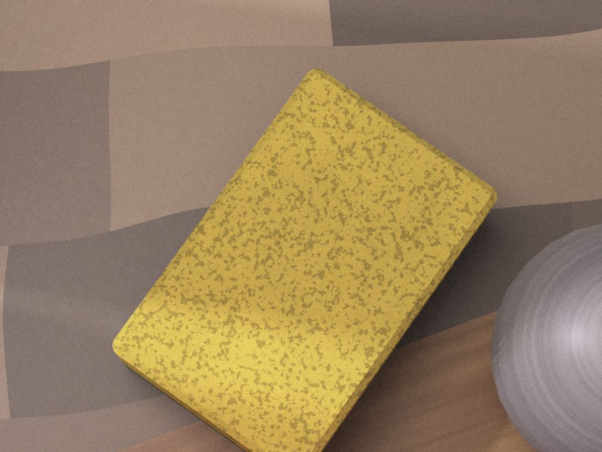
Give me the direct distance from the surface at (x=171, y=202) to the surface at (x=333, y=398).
About 8.6 centimetres.

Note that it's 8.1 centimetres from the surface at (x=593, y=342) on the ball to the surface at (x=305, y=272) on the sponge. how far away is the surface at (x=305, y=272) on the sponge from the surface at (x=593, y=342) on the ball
8.1 centimetres, as you mentioned.

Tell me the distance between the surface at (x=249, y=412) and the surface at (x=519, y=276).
I get 8.1 centimetres.

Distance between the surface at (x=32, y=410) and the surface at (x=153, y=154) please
8.2 centimetres

